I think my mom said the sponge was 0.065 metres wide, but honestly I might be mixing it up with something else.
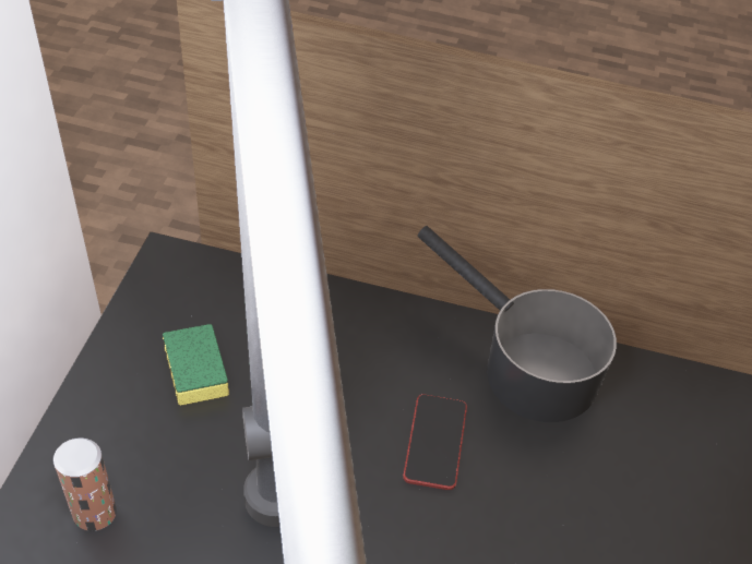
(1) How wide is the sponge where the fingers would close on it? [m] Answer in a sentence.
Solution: Edge to edge, the sponge spans 0.07 metres.
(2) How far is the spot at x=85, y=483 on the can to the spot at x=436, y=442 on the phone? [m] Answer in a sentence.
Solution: Measured in 3D, the distance from the spot at x=85, y=483 on the can to the spot at x=436, y=442 on the phone is 0.461 metres.
